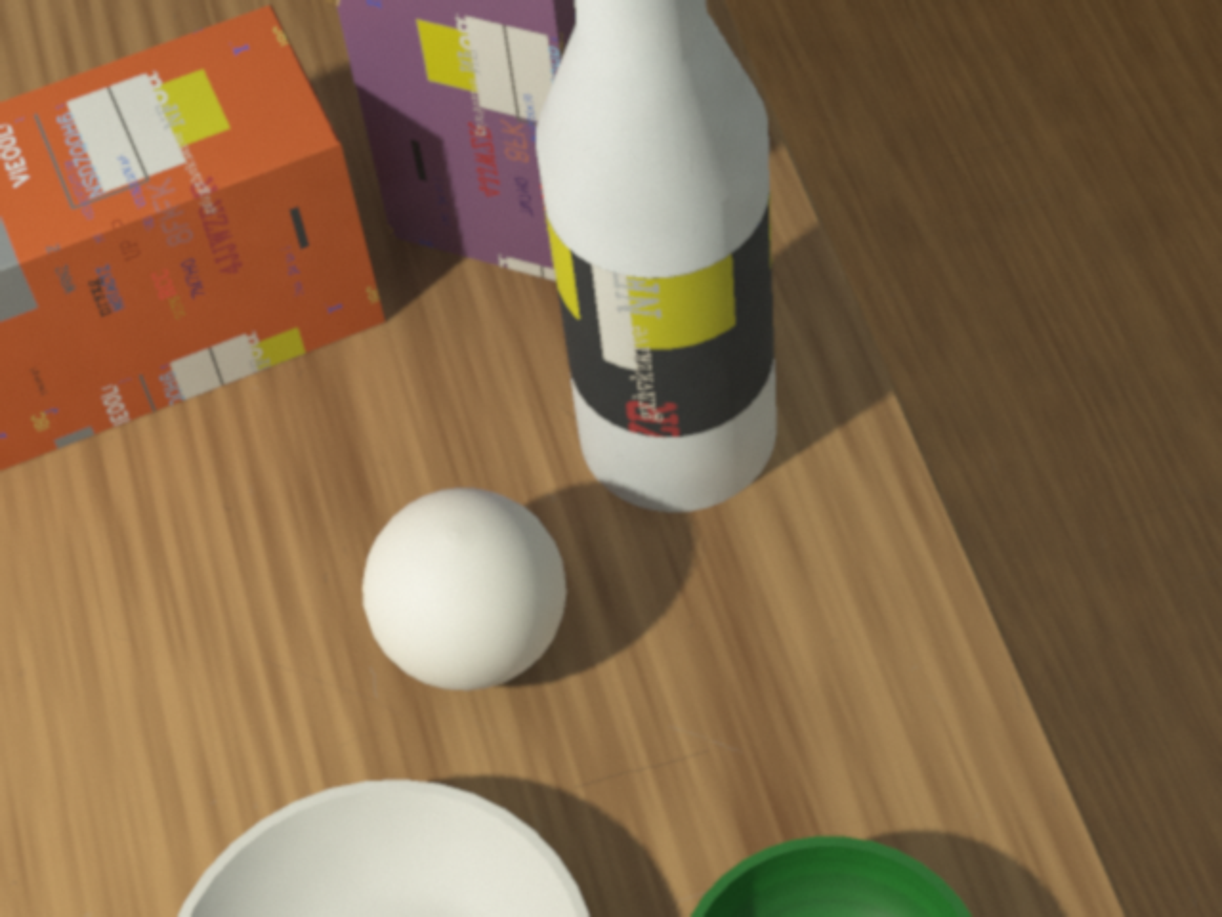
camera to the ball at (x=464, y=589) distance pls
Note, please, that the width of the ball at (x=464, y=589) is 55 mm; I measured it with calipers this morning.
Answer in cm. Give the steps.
Actual size = 5.5 cm (from the question)
Edge pixels: (363, 588), (564, 588)
Size in pixels = 564 - 363 = 201 px
Focal length: about 2470 px
Distance = focal length * actual size / size in pixels = 2470 * 5.5 / 201 = 67.6 cm
